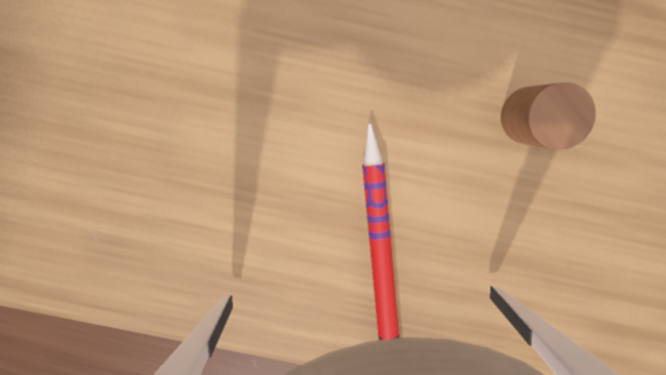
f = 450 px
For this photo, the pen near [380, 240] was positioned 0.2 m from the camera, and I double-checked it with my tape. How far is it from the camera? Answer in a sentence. Seen from the camera, the pen near [380, 240] lies at a depth of 0.2 m.
